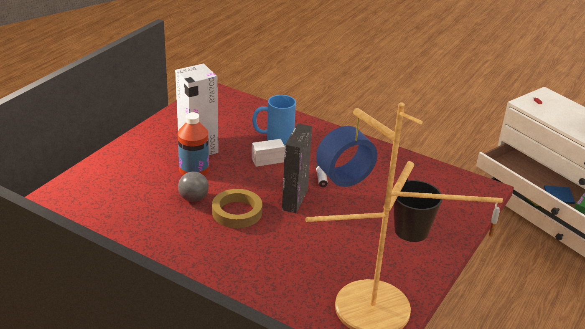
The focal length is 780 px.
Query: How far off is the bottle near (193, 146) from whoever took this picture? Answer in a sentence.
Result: It's roughly 173.7 centimeters from the lens.
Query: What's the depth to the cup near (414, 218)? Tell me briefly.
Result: About 134.2 centimeters from the camera.
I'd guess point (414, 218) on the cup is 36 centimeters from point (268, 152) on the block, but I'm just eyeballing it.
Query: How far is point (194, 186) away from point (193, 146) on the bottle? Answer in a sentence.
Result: That's roughly 11.3 centimeters.
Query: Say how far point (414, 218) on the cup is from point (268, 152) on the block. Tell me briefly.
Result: Around 56.2 centimeters.
